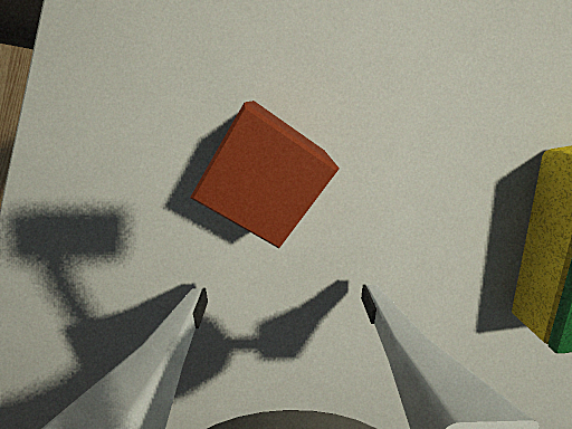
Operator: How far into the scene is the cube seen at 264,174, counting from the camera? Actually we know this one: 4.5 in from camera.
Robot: 4.5 in.
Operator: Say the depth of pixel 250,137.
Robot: 4.3 in.
